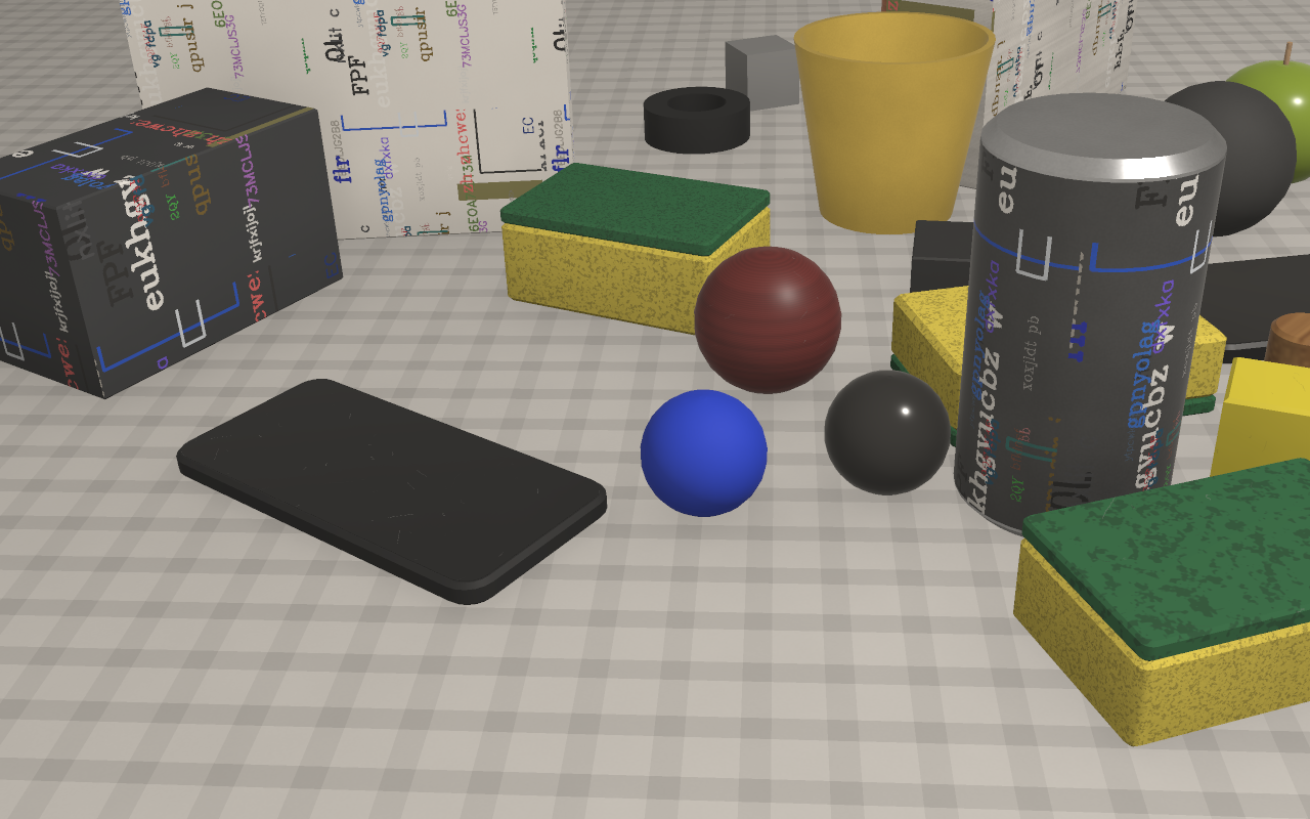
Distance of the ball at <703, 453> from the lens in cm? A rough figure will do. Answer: Approx. 43 cm
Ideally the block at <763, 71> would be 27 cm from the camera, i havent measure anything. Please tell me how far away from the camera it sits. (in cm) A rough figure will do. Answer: Approx. 80 cm
